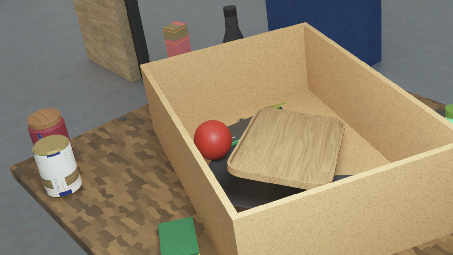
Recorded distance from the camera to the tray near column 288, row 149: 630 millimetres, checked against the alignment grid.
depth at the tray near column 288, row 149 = 630 millimetres
